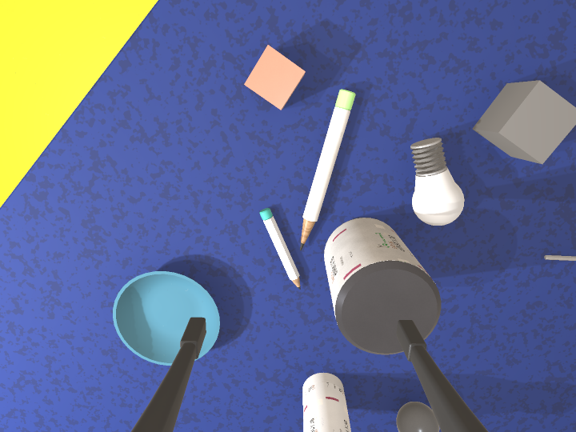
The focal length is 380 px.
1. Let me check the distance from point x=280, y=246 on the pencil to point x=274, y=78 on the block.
5.9 inches.
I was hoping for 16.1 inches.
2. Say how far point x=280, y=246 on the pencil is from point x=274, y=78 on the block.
5.9 inches.
